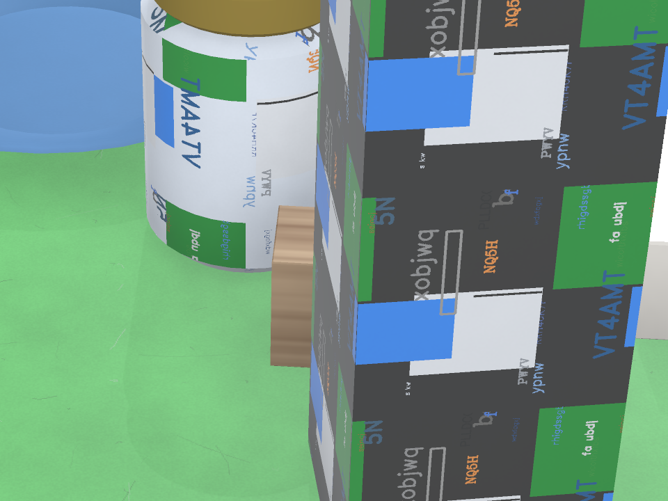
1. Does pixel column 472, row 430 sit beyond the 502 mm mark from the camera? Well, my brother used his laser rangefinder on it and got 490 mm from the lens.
Nope
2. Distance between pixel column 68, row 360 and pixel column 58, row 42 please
I get 171 mm.
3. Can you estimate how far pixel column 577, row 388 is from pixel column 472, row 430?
I get 26 mm.
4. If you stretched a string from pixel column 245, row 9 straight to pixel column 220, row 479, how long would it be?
I get 128 mm.
